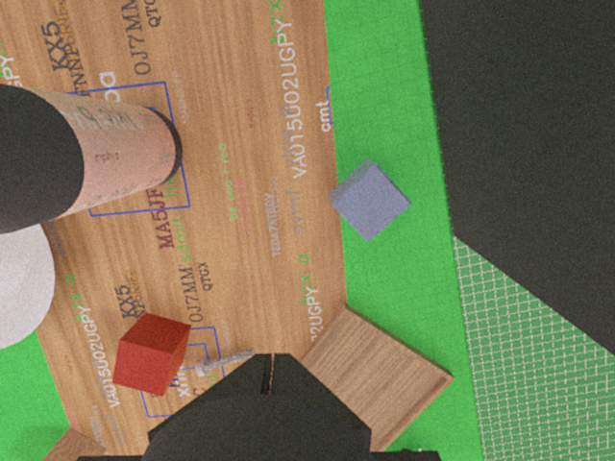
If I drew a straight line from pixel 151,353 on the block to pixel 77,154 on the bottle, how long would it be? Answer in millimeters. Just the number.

176

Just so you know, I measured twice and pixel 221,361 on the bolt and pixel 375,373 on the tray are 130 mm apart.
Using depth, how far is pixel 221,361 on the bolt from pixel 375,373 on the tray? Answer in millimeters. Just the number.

130

